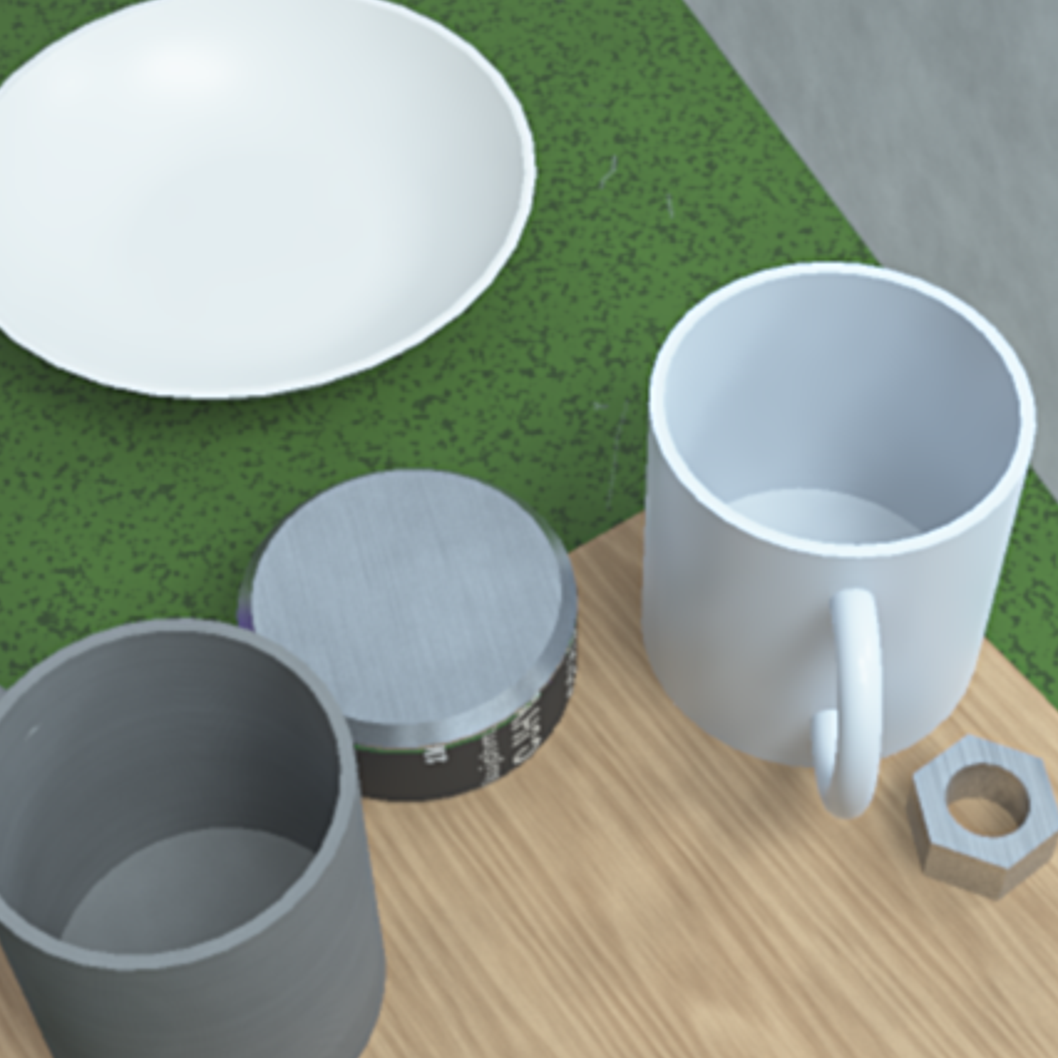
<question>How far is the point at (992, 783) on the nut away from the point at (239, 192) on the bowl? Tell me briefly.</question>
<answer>I get 29.7 centimetres.</answer>
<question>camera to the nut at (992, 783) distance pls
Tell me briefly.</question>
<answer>I'd say 53.4 centimetres.</answer>
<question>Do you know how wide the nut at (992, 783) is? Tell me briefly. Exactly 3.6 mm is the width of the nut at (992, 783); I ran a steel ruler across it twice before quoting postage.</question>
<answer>3.6 mm can't be right. It looks like about 3.6 centimetres.</answer>
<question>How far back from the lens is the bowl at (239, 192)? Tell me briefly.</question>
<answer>The camera is 67.6 centimetres from the bowl at (239, 192).</answer>
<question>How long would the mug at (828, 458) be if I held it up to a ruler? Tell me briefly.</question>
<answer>It comes to about 12.4 centimetres.</answer>
